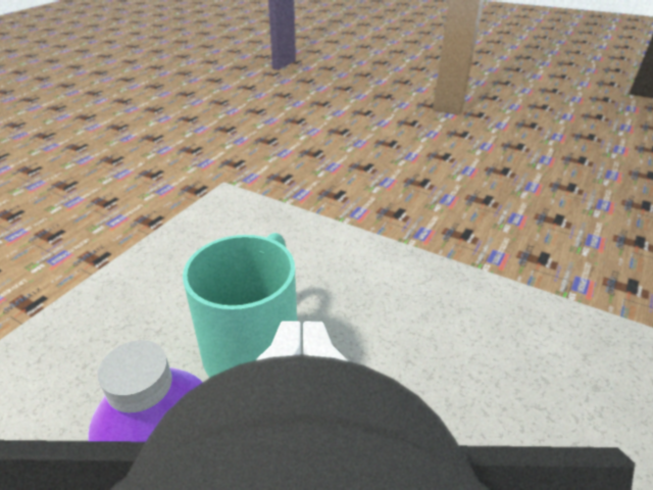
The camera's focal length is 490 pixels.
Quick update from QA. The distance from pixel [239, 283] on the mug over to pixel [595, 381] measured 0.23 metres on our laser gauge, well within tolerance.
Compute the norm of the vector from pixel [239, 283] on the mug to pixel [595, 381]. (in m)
Straight line: 0.23 metres.

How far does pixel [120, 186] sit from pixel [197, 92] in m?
It comes to 0.799 metres.

